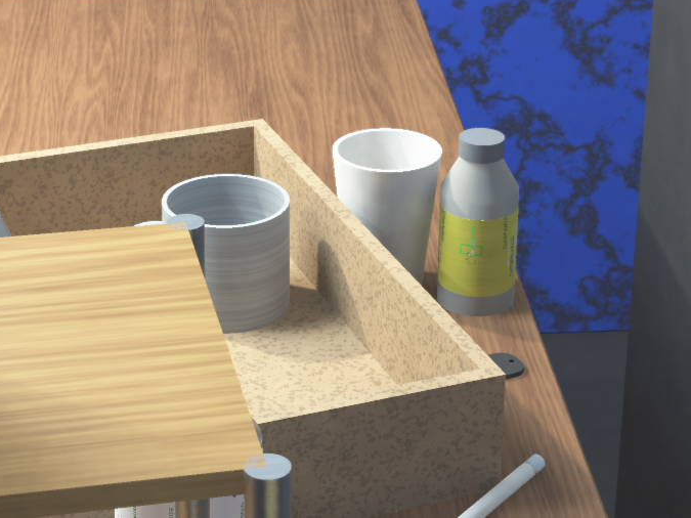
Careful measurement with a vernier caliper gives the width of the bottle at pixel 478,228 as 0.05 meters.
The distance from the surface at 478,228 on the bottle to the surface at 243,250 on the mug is 0.15 meters.
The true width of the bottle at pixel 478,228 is 0.05 meters.
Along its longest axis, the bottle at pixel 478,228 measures 0.12 meters.
